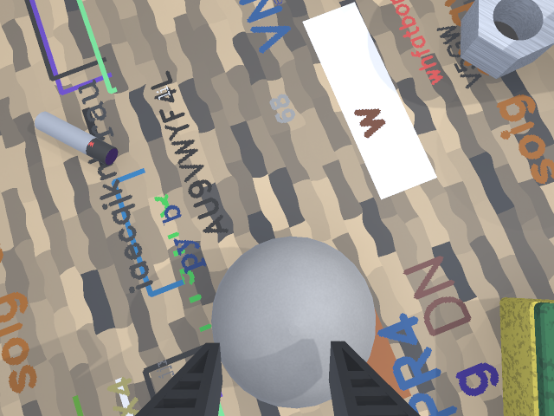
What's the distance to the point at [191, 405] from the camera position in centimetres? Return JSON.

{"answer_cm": 9.8}

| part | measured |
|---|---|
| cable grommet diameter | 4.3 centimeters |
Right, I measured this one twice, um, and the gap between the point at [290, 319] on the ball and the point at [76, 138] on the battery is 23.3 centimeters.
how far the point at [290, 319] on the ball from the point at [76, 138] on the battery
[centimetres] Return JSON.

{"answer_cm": 23.3}

